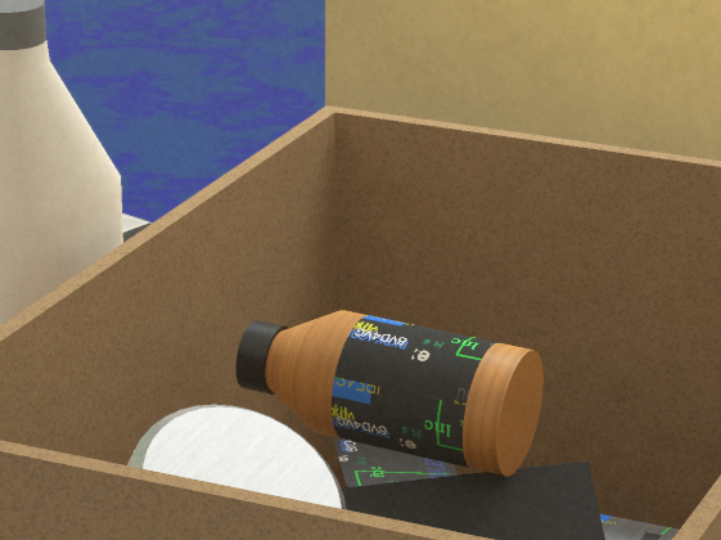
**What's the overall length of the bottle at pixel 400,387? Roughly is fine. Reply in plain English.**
Probably 13 centimeters.

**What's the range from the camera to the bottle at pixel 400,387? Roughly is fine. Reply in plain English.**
110 centimeters.

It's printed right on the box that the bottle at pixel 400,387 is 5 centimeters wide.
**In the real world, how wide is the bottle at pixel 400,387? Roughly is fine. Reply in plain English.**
5 centimeters wide.

